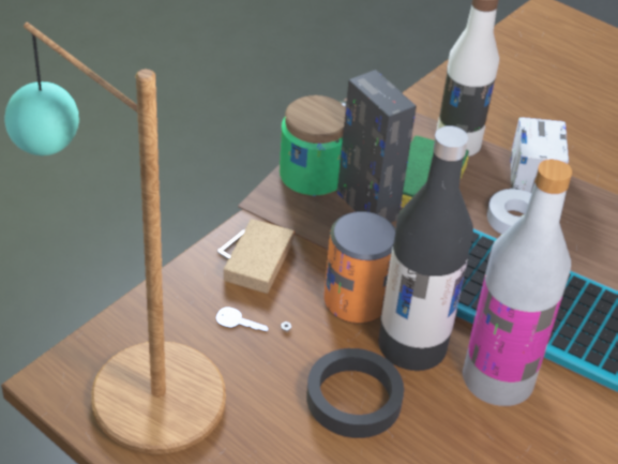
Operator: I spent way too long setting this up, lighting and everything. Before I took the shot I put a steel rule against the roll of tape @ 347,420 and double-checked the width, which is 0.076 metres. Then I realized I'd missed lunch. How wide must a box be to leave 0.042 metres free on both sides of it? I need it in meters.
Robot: It works out to 0.16 metres.
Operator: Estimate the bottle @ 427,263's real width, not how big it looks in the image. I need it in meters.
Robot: 0.056 metres wide.
